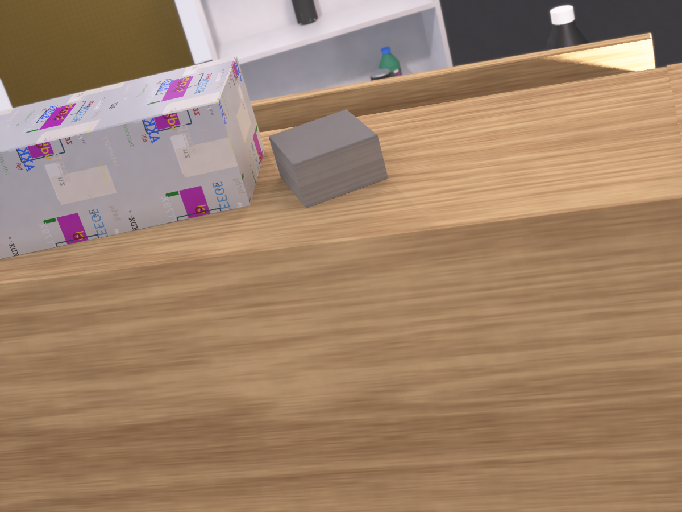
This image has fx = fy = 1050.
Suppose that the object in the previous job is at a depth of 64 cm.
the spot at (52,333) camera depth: 62.4 cm
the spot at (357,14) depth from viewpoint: 325.6 cm
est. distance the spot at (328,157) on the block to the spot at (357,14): 275.3 cm
